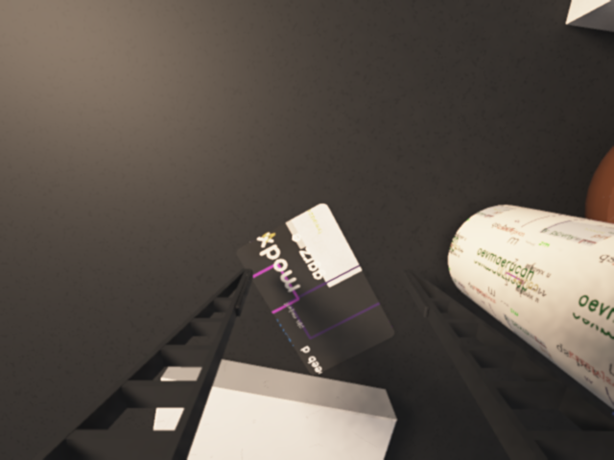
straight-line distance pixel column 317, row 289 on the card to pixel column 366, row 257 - 3 centimetres.
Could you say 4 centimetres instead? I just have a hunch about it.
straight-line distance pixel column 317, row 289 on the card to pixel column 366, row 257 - 3 centimetres.
